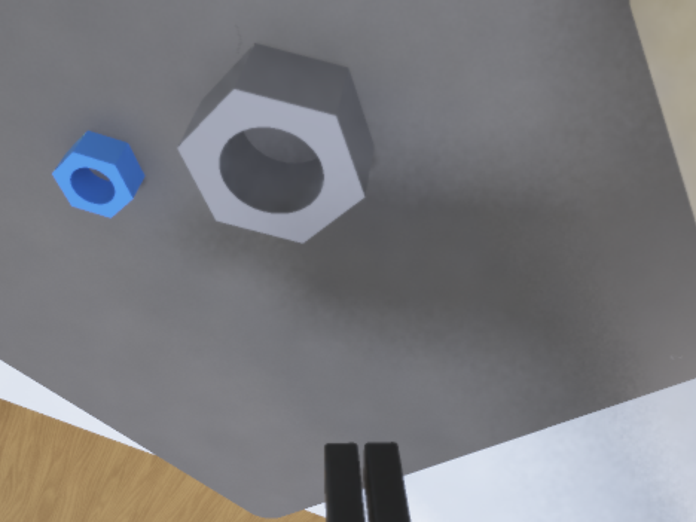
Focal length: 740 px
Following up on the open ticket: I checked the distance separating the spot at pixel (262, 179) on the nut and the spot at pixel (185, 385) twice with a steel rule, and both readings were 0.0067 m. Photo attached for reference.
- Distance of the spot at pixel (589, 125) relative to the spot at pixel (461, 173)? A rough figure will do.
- Straight line: 0.03 m.
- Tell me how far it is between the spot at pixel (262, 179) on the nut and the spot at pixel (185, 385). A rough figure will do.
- I think there's been a mix-up: it looks like 0.11 m, not 0.0067 m.
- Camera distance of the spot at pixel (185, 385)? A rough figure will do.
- Roughly 0.27 m from the viewpoint.
